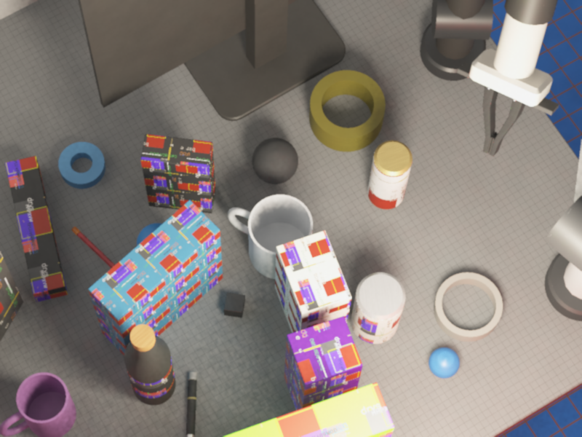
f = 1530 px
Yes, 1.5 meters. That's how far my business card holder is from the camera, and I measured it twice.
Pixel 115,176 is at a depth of 2.2 meters.
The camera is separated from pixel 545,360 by 2.1 meters.
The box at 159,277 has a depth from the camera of 1.9 meters.
